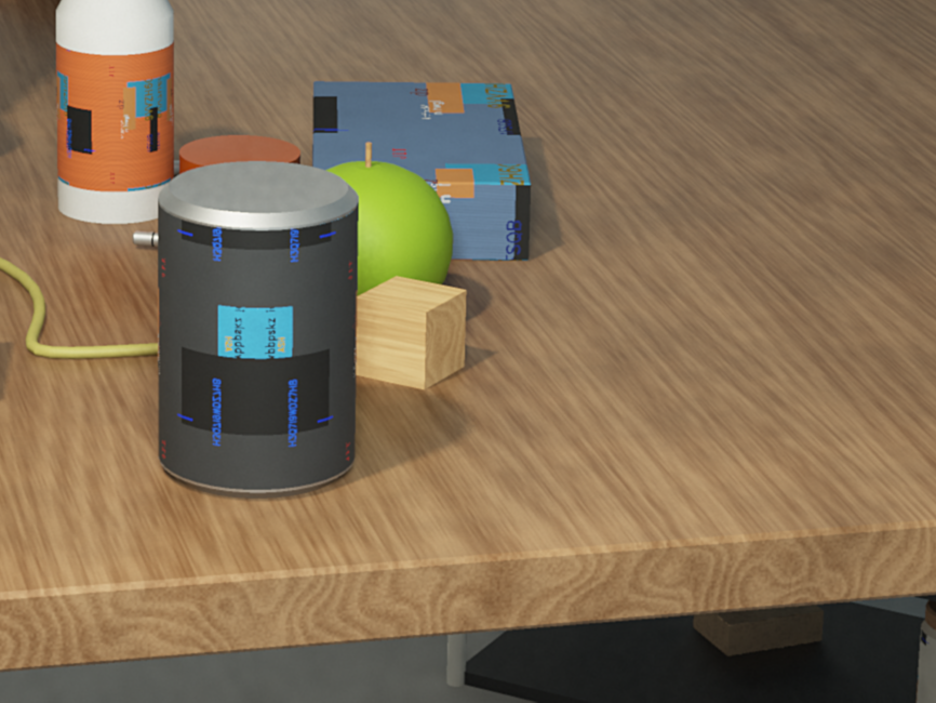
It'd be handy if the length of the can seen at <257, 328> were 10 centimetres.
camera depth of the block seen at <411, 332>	141 centimetres
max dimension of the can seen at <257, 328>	13 centimetres
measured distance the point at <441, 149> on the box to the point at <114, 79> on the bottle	15 centimetres
